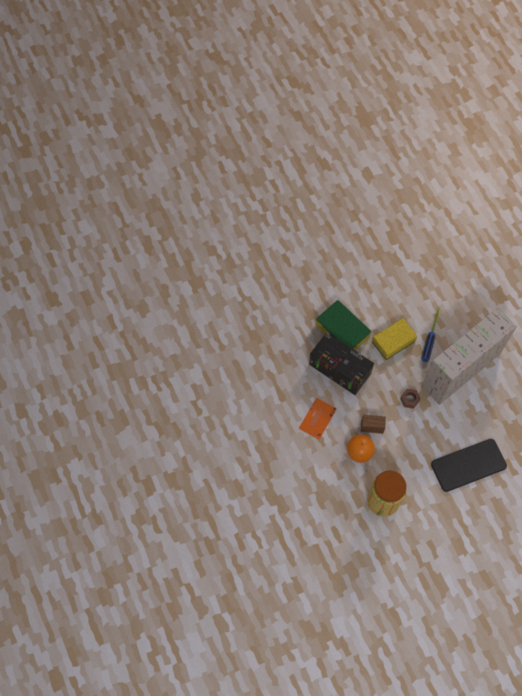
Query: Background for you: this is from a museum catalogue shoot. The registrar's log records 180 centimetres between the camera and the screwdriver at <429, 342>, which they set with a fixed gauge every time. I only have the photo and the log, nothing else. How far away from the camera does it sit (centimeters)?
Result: 180 cm
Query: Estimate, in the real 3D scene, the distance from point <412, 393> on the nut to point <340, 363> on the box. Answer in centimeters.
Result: around 15 cm
